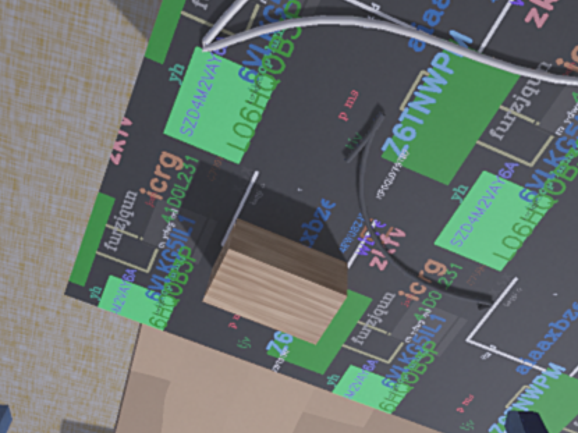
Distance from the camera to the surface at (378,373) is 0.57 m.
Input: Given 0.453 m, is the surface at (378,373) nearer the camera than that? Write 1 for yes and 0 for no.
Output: 0
